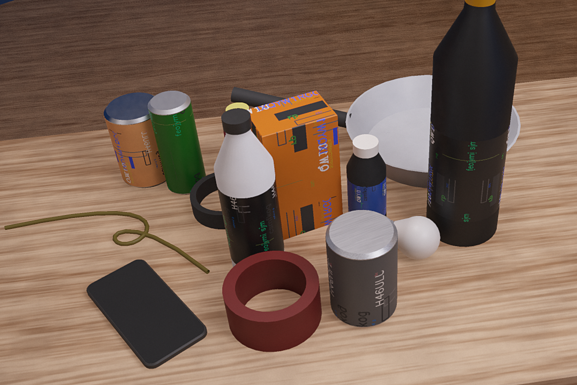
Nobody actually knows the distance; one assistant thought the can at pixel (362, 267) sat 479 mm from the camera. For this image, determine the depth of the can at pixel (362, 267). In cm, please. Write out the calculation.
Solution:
Physical span ~ 7.1 cm
Edges: (327, 268), (397, 268)
Span in the image = 397 - 327 = 70 px
Focal length ~ 730 px
Distance = focal length * physical span / span in the image = 730 * 7.1 / 70 = 74.0 cm
